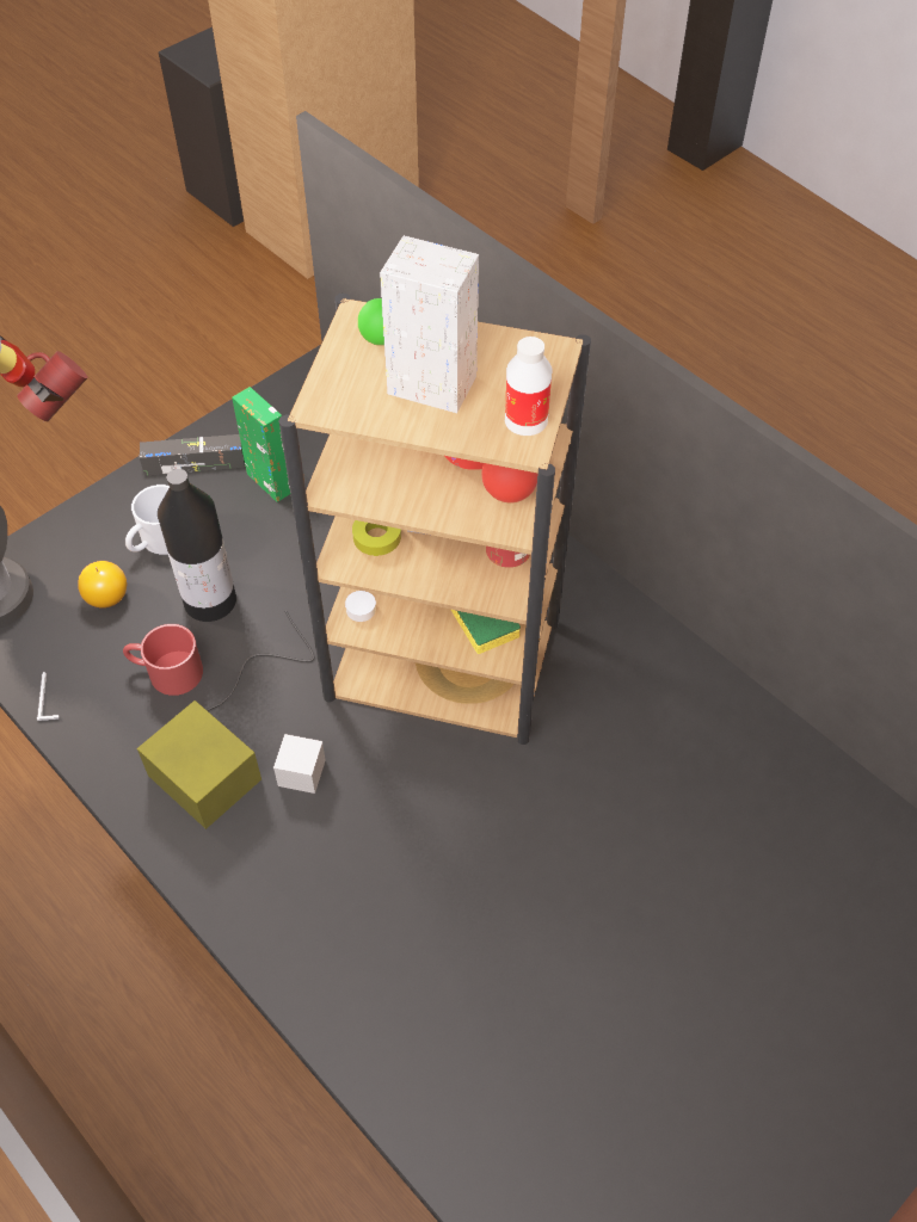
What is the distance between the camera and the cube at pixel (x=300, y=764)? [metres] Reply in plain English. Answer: The camera sees the cube at pixel (x=300, y=764) at a depth of 1.88 metres.
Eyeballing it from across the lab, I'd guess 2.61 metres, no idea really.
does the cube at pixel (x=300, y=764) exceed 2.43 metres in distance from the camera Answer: No
